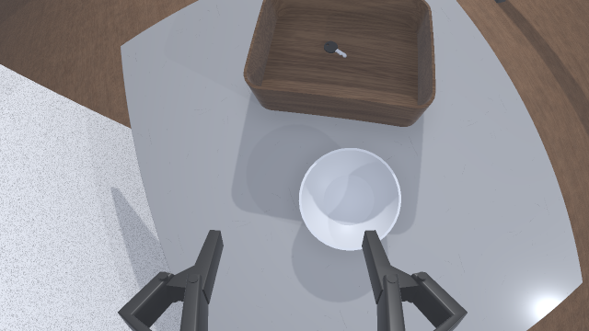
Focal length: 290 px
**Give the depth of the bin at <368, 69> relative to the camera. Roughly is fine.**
It's roughly 0.4 metres from the lens.

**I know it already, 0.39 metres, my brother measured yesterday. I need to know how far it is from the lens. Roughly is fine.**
The stated value is 0.39 metres.

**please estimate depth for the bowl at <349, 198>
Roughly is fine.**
It's 0.36 metres away.

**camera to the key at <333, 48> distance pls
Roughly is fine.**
The depth is 0.4 metres.

